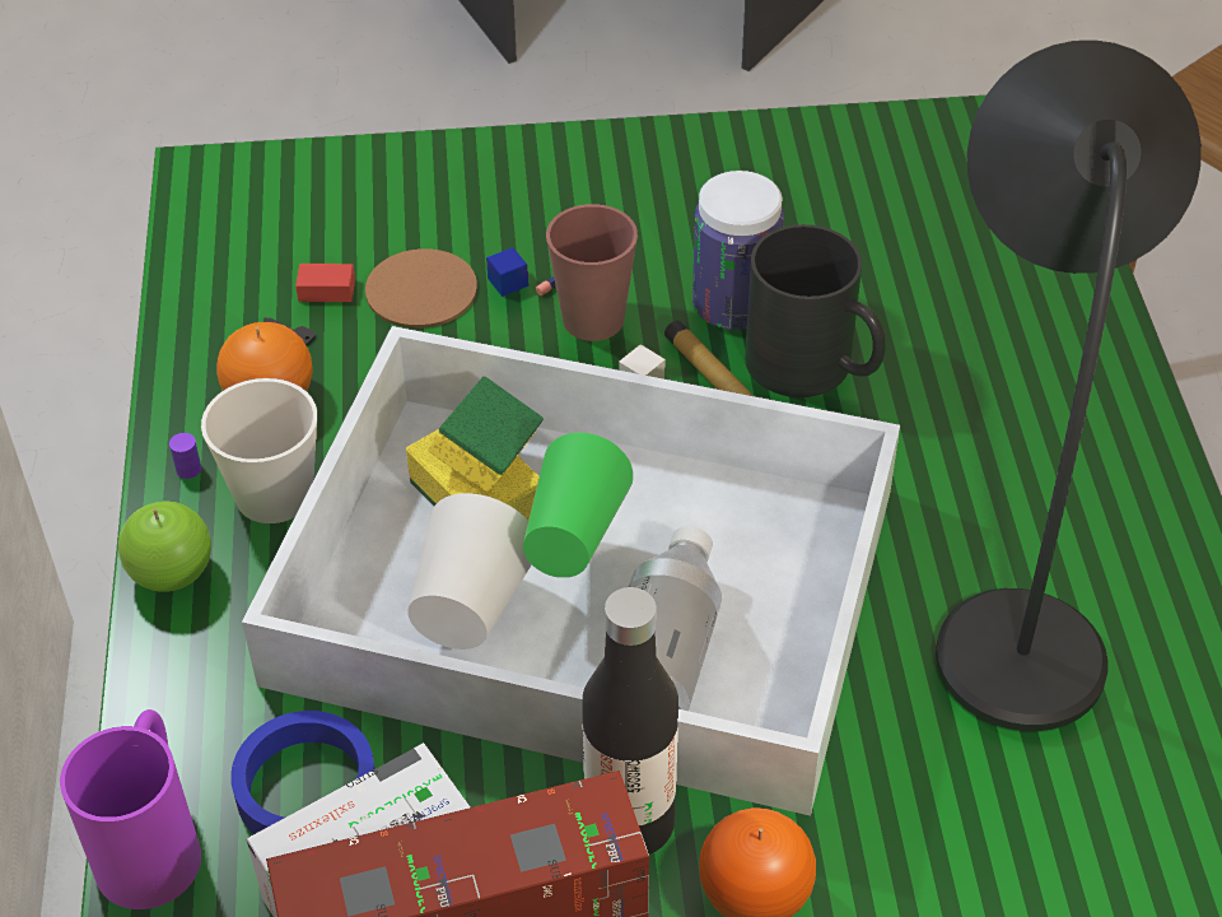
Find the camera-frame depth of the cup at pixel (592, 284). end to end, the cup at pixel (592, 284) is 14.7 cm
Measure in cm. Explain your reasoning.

Real span ≈ 14.7 cm (your figure)
Edges: (585, 205), (611, 335)
Span in the image = √((611 - 585)² + (335 - 205)²) = 133 px
Focal length ≈ 1980 px
Distance from the camera = focal length · real span / span in the image = 1980 · 14.7 / 133 = 218.8 cm
